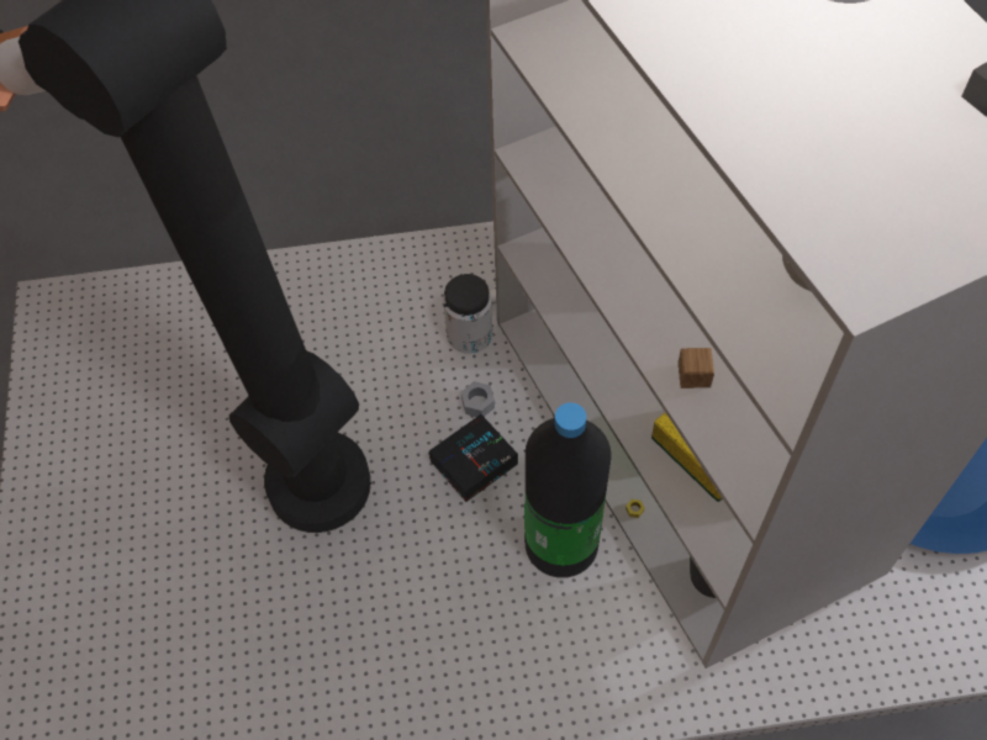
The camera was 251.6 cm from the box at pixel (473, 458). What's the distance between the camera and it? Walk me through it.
Depth = 251.6 cm (given)
Answer: 251.6 cm
